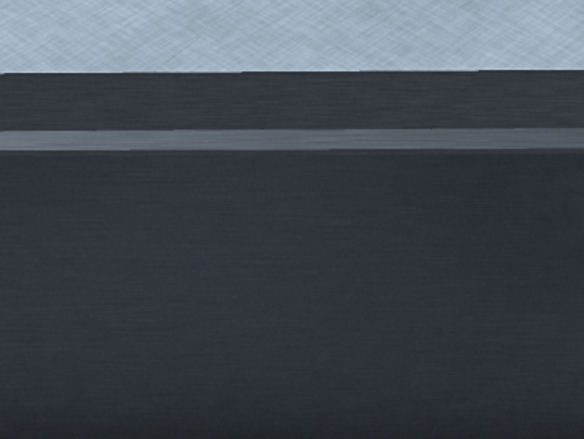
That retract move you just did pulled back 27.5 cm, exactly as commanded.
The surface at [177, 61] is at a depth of 101.3 cm.
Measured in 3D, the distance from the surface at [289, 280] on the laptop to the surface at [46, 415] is 12.2 cm.
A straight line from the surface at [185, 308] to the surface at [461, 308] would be 8 cm long.
